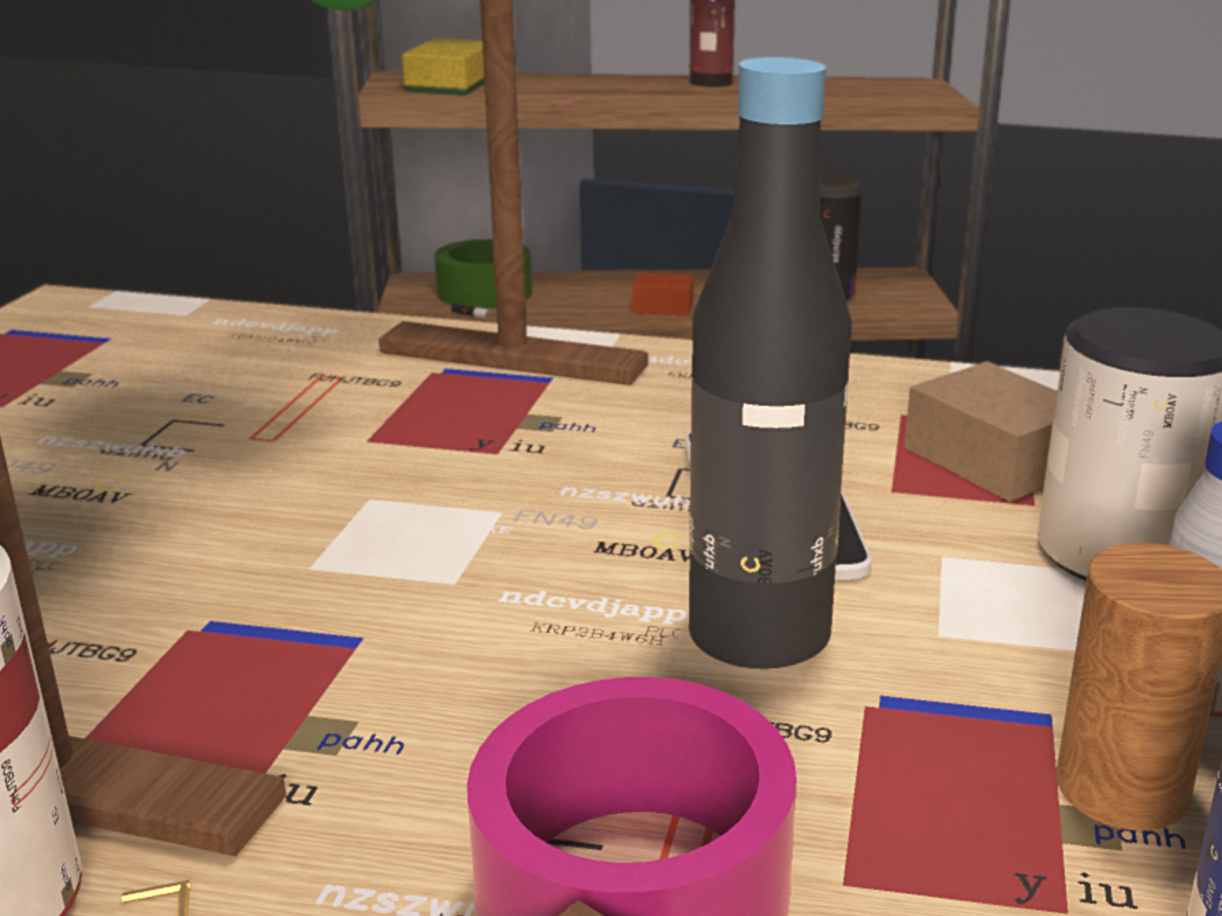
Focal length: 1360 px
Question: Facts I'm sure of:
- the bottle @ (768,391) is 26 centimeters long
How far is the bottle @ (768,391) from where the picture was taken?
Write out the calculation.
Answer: Actual span = 26.0 cm (as stated)
Endpoints: (766, 668), (775, 58)
Span in the image = √((775 − 766)² + (668 − 58)²) = 610 px
Distance from the camera = focal length × actual span / span in the image = 1360 × 26.0 / 610 = 58.0 cm
